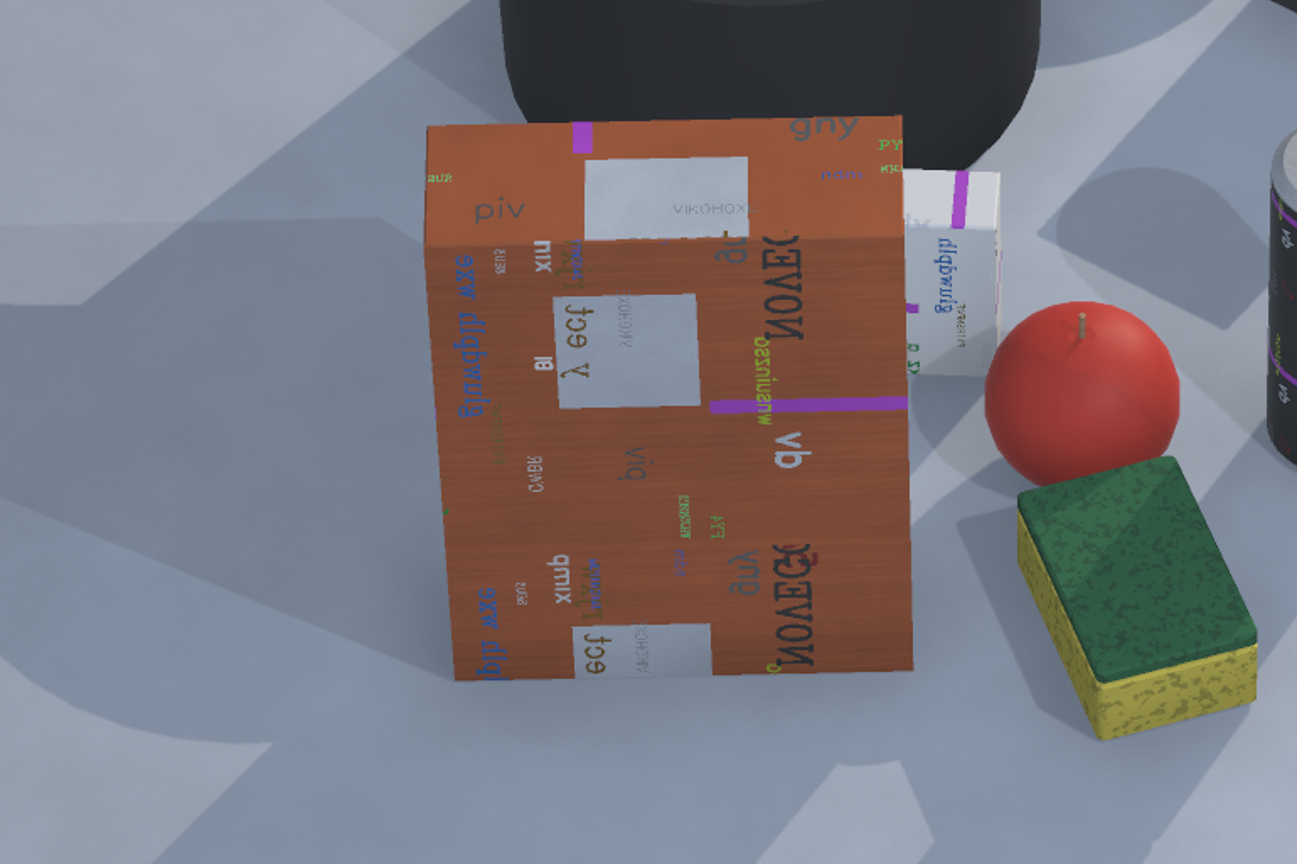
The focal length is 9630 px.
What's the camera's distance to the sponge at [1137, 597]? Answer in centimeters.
325 cm
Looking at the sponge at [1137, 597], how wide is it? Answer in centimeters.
6 cm
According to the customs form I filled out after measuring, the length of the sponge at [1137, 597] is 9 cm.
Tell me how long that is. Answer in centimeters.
9 cm
